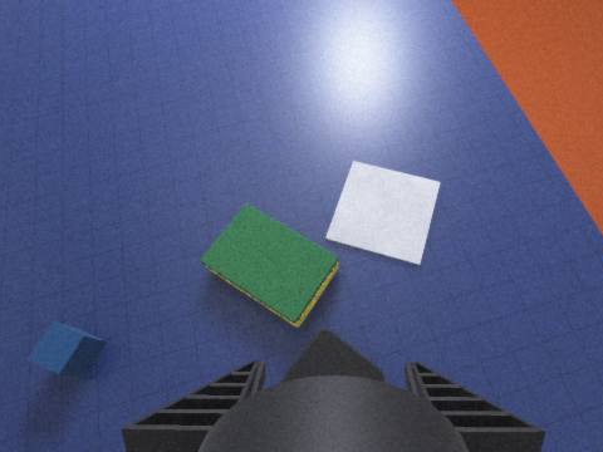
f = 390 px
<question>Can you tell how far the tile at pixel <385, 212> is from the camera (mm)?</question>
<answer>The depth is 383 millimetres.</answer>
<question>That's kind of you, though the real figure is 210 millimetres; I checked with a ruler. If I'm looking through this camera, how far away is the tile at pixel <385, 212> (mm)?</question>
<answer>It's 210 millimetres away.</answer>
